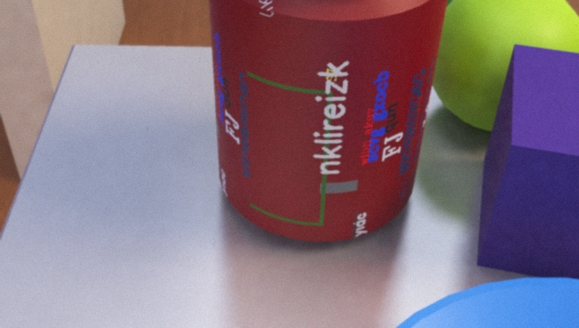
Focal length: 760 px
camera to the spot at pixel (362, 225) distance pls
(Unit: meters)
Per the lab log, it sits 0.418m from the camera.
0.418
